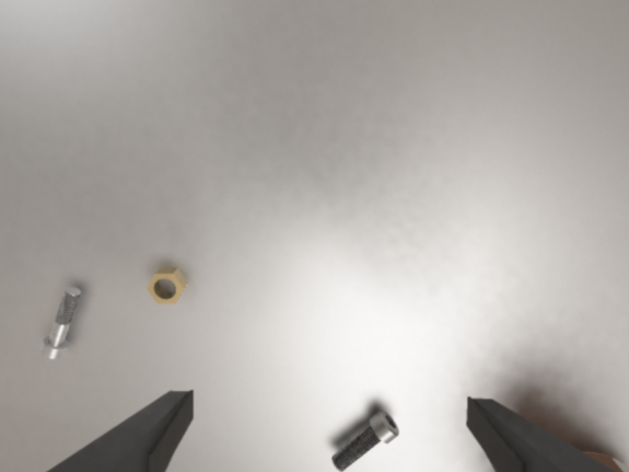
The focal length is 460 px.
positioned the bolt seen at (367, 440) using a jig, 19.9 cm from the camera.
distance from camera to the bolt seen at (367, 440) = 19.9 cm
